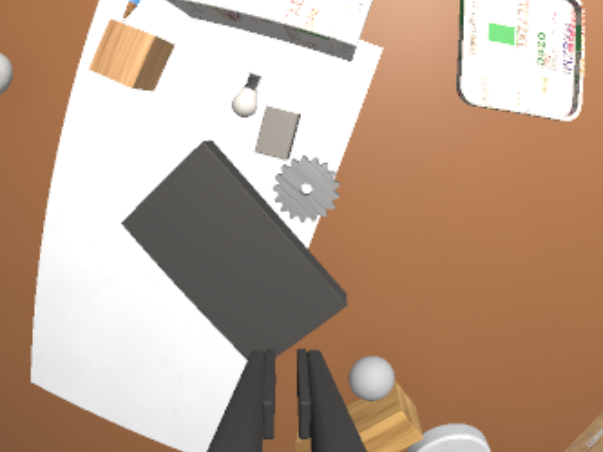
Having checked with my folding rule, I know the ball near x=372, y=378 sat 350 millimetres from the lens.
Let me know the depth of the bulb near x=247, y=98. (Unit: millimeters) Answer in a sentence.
It's 325 millimetres away.
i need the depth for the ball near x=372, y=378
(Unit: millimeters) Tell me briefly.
According to the information above, 350 millimetres.
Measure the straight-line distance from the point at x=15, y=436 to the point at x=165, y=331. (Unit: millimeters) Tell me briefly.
311 millimetres
